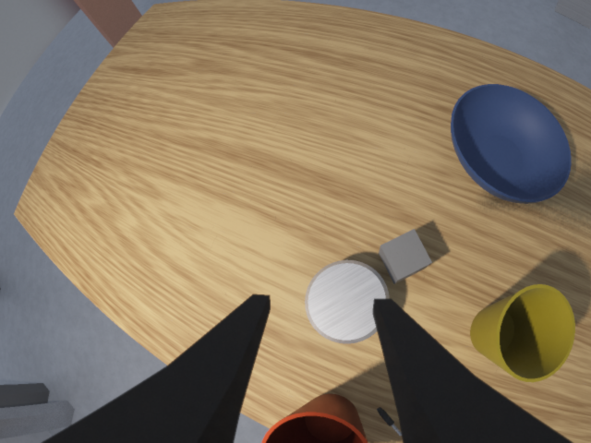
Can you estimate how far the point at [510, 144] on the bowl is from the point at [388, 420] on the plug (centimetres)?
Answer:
37
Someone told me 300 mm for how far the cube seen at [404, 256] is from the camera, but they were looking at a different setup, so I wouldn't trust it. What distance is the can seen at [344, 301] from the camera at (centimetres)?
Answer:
29.6
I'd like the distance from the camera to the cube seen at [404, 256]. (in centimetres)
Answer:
29.2
